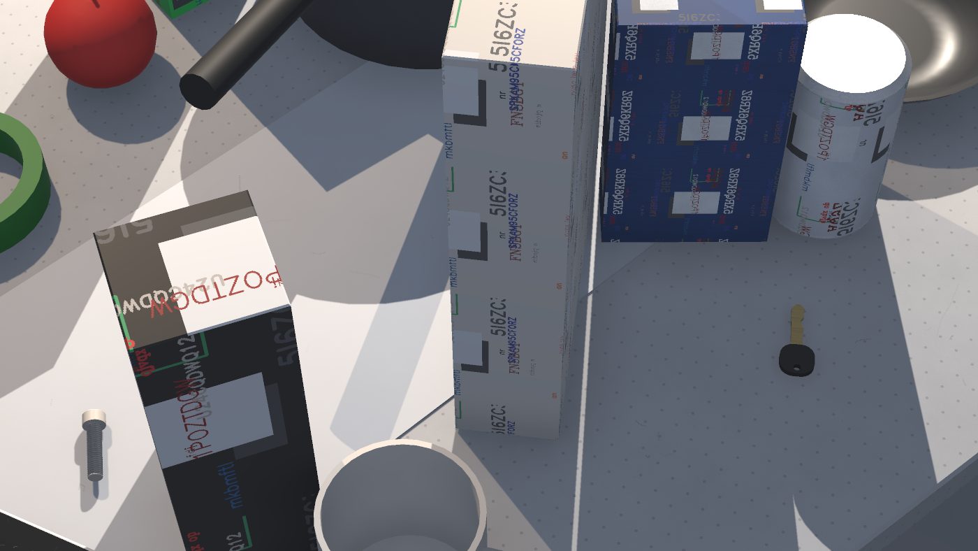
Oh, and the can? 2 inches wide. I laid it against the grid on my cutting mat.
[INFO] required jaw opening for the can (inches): 2
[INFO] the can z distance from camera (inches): 33
